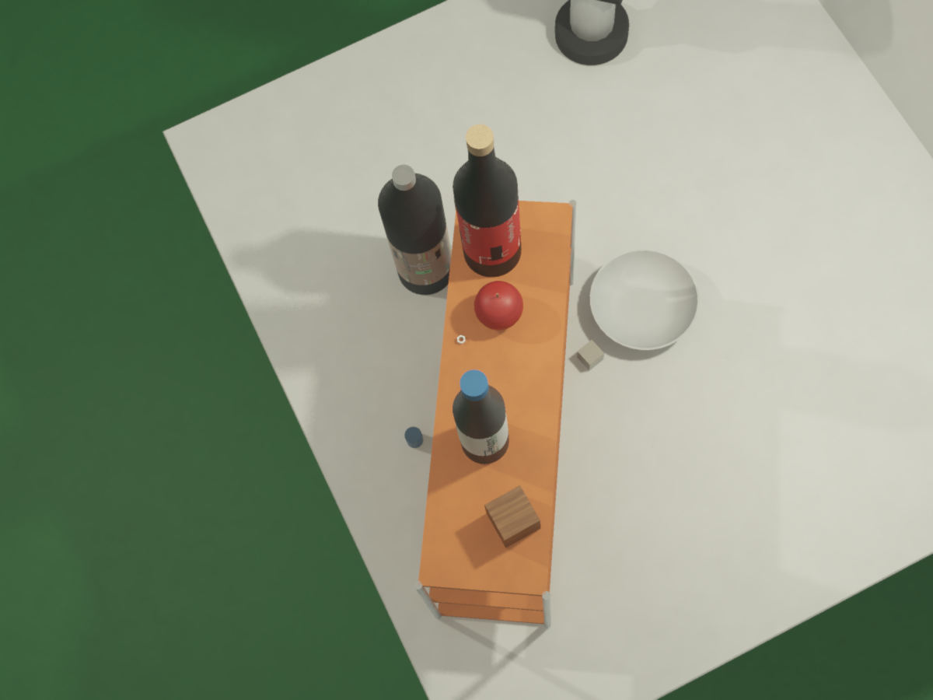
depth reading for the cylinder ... 1.8 meters
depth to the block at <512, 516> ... 1.46 meters
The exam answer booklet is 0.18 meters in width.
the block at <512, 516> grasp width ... 0.05 meters
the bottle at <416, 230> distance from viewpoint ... 1.69 meters
